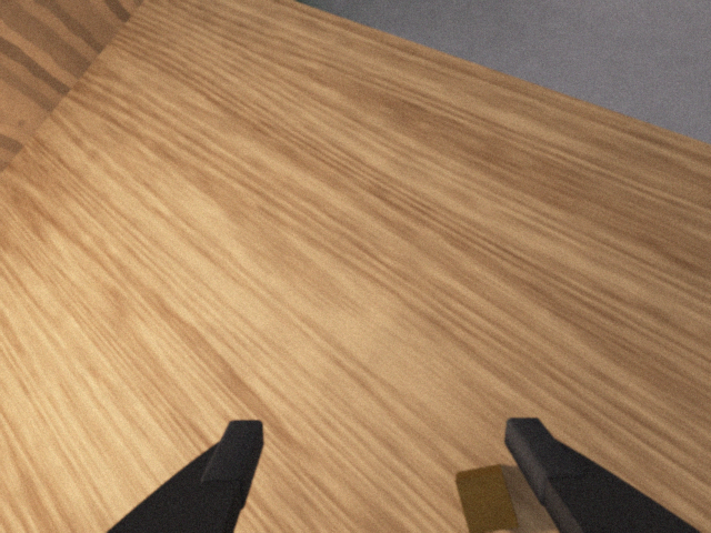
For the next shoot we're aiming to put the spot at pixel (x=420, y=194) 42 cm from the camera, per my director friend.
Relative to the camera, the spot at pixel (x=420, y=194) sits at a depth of 49.3 cm.
